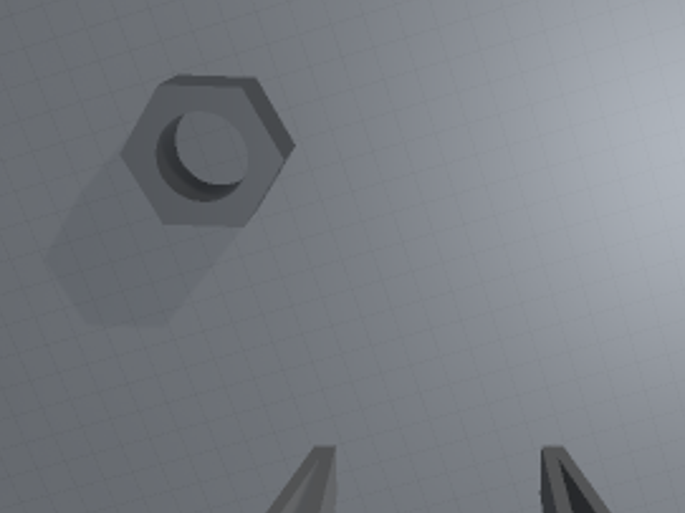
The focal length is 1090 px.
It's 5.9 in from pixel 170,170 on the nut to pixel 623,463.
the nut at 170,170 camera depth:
11.3 in.
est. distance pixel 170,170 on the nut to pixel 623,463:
5.9 in.
